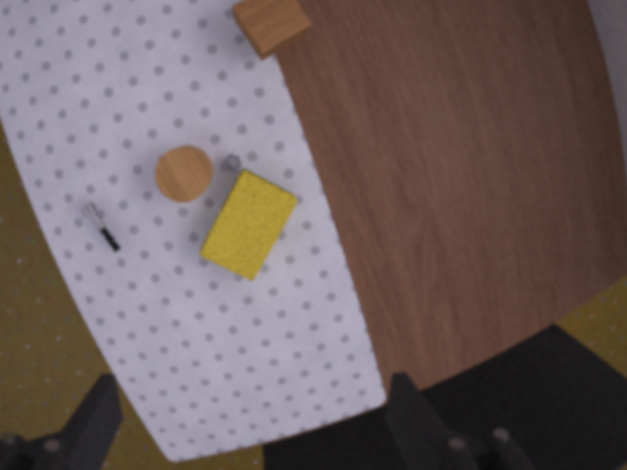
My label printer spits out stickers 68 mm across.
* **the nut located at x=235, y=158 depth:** 386 mm
